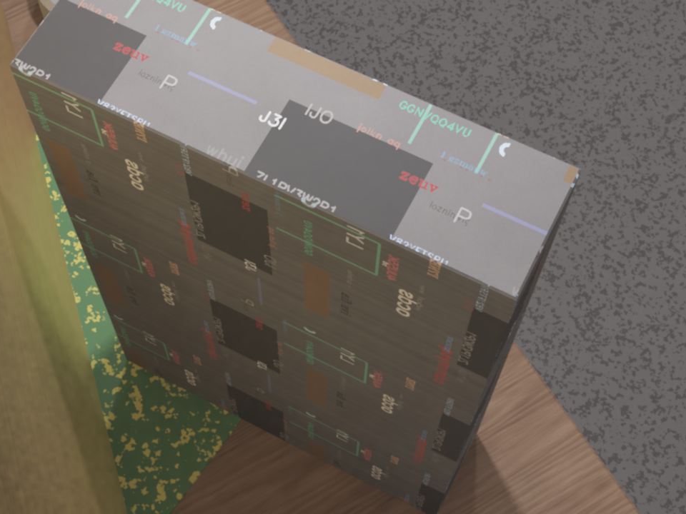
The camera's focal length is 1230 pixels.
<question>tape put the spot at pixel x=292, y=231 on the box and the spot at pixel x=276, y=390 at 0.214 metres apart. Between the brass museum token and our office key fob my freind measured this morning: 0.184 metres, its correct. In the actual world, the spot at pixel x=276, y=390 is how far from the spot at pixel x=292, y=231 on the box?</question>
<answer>0.214 metres</answer>
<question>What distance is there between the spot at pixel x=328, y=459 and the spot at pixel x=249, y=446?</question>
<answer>0.052 metres</answer>
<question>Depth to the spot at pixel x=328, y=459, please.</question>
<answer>0.759 metres</answer>
